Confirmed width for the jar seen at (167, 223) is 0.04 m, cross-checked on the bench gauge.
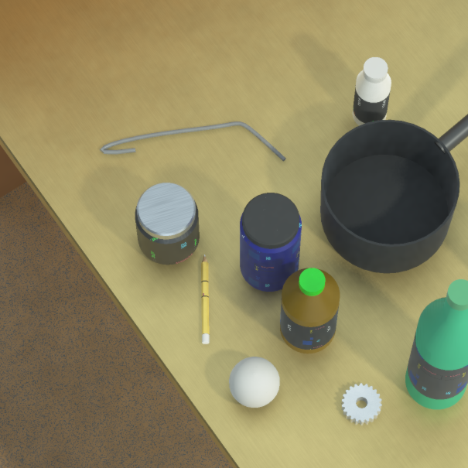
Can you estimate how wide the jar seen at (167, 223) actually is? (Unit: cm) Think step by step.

Physical size = 4.0 cm (as stated)
There's nothing to calculate: the width is 4.0 cm.
